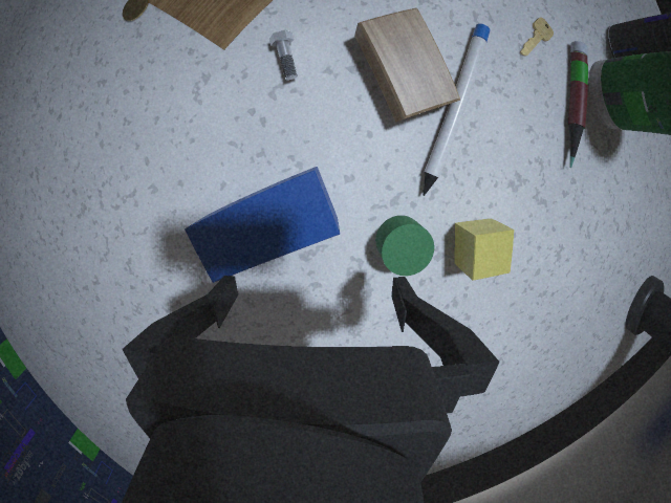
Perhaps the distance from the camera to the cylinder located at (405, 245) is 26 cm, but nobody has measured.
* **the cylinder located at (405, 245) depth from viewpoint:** 16 cm.
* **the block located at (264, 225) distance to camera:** 14 cm.
